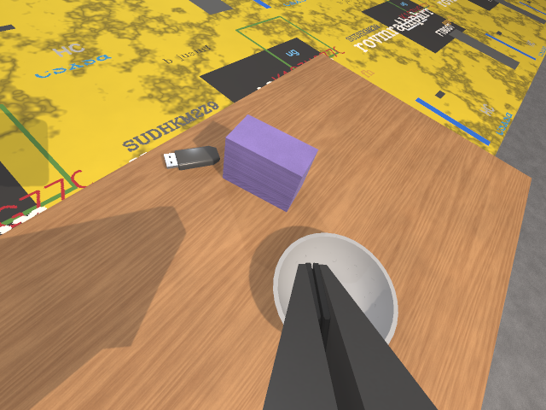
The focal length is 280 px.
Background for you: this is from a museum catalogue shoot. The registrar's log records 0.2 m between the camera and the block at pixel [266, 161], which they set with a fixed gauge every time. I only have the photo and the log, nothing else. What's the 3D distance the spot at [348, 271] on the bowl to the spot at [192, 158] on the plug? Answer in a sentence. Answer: It comes to 0.153 m.
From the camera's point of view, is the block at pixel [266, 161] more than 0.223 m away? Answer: nope
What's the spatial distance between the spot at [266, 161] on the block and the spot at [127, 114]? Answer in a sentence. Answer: I get 0.15 m.
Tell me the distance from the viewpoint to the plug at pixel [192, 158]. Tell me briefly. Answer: 0.234 m.
